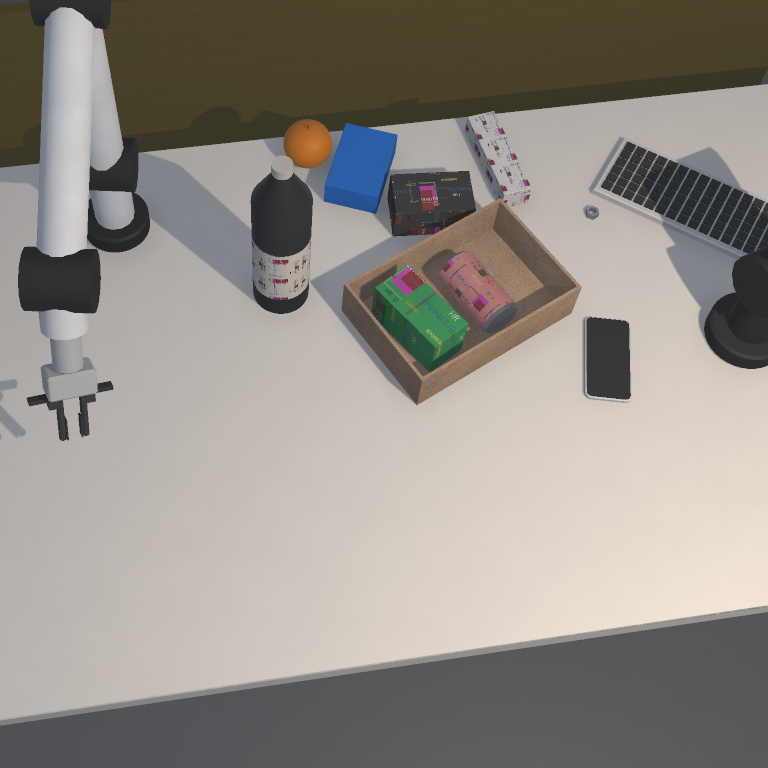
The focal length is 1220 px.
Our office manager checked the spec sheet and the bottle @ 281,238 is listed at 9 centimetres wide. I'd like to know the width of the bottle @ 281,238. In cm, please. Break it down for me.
Actual size ≈ 9.0 cm, as given
Answer: 9.0 cm
